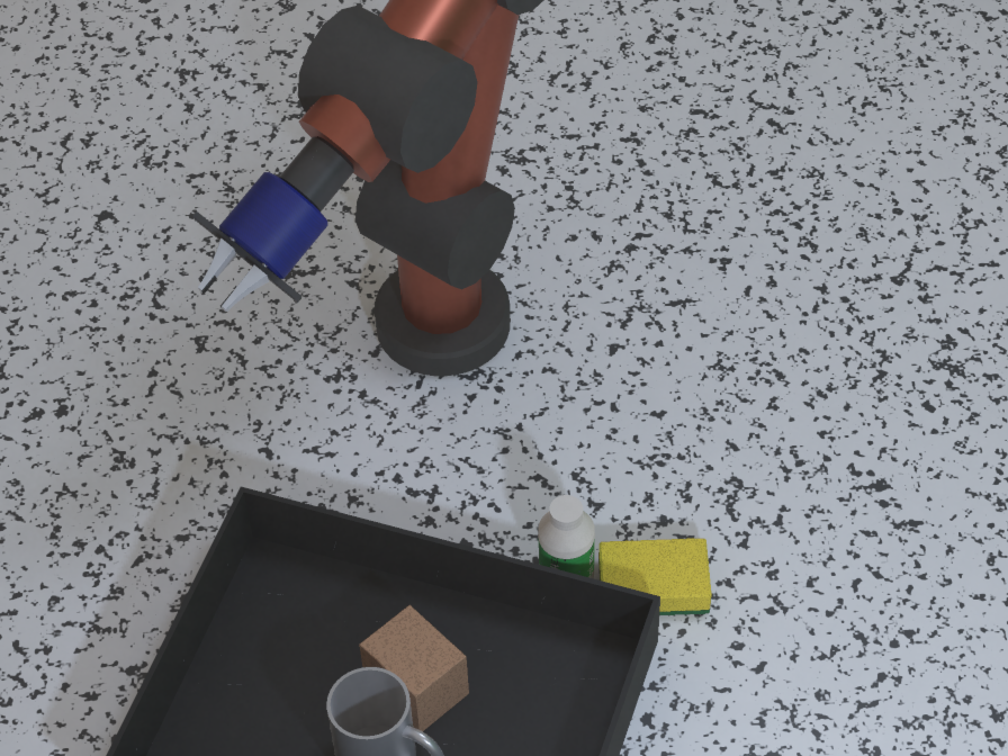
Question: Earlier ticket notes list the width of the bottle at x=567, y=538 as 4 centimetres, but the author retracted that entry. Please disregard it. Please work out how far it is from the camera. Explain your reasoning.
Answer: Actual size: about 5.0 cm
Opposite edges: (539, 536), (594, 536)
Size in the image = 594 - 539 = 55 px
Focal length: about 2220 px
Distance = focal length * actual size / size in the image = 2220 * 5.0 / 55 = 201.8 cm
